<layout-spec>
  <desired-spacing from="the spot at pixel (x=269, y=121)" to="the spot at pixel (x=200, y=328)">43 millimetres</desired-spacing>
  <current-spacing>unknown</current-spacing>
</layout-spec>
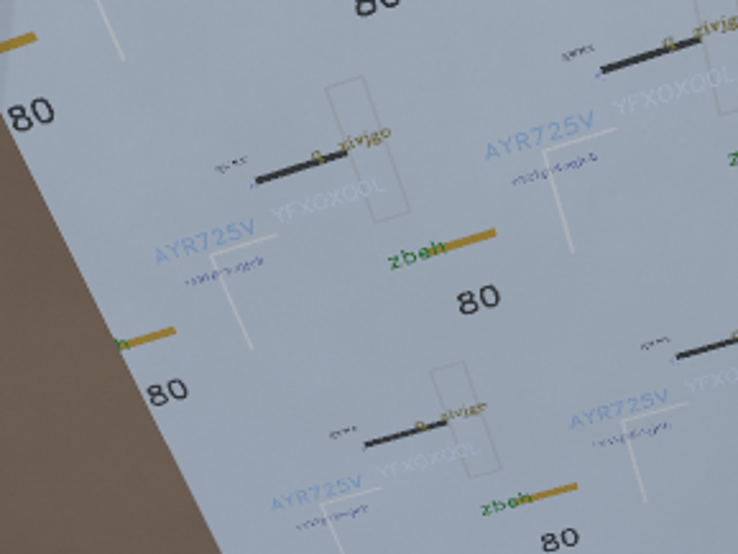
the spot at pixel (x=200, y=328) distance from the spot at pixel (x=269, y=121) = 42 millimetres
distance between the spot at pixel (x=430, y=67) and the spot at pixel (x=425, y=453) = 77 millimetres
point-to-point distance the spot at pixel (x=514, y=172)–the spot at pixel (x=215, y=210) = 50 millimetres
